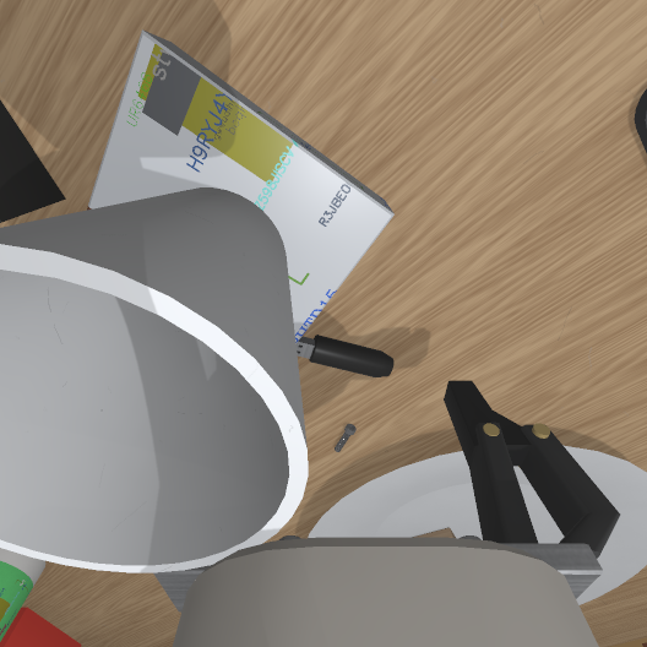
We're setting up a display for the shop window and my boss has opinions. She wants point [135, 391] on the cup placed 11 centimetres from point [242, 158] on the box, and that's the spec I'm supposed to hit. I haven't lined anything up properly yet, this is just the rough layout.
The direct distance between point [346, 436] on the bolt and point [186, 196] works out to 15.8 centimetres.
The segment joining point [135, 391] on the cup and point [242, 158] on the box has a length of 7.7 centimetres.
